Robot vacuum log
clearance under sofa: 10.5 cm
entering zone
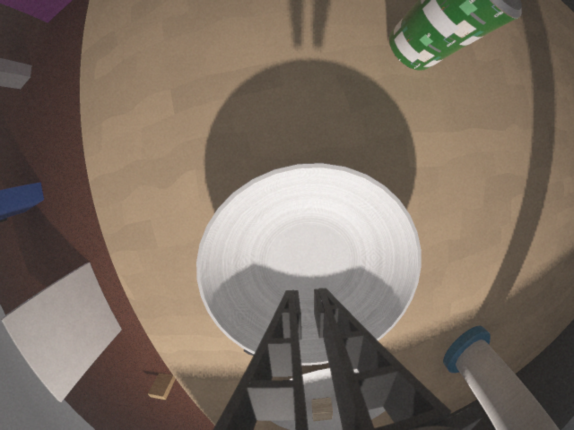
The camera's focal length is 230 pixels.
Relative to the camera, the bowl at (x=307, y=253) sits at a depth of 21.3 cm.
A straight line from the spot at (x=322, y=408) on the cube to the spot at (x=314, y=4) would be 49.1 cm long.
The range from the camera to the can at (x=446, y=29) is 9.7 cm.
